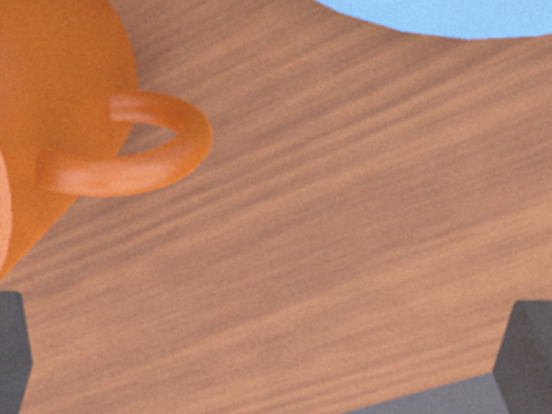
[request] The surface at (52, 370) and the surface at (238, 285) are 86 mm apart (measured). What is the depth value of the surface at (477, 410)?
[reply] about 257 mm
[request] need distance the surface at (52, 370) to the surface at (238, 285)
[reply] 86 mm
